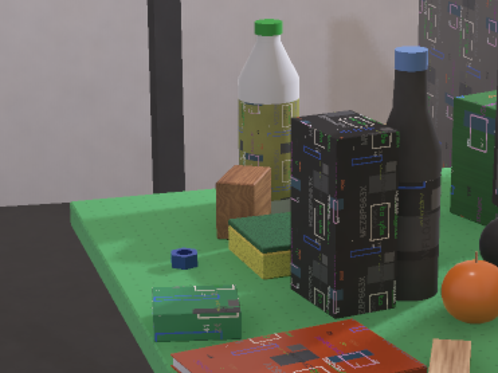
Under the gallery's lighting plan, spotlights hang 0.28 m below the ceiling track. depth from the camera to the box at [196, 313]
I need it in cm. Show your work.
Actual span ≈ 7.6 cm
Edge pixels: (153, 314), (241, 311)
Span in the image = √((241 - 153)² + (314 - 311)²) = 88 px
Focal length ≈ 1550 px
Distance = focal length × actual span / span in the image = 1550 × 7.6 / 88 = 133.9 cm
